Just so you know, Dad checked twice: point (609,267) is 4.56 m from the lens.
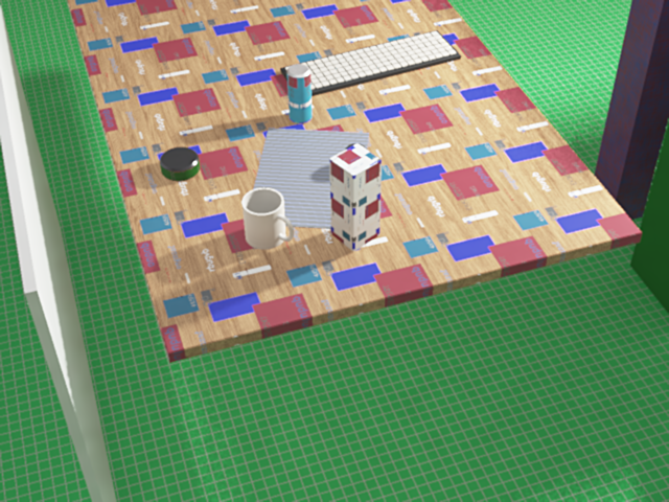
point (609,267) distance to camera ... 4.56 m
